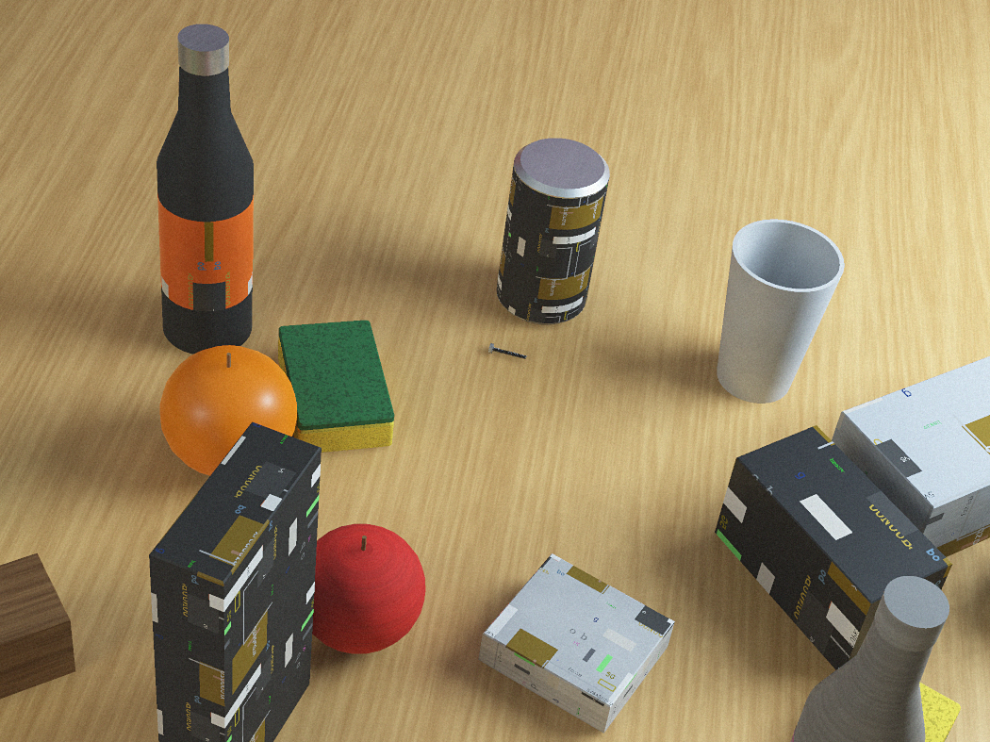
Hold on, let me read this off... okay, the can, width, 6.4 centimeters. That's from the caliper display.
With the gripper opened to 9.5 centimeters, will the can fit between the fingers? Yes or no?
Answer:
Yes.
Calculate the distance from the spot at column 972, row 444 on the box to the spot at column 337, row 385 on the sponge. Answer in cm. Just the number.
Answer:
41
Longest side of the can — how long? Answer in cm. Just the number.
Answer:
13.3
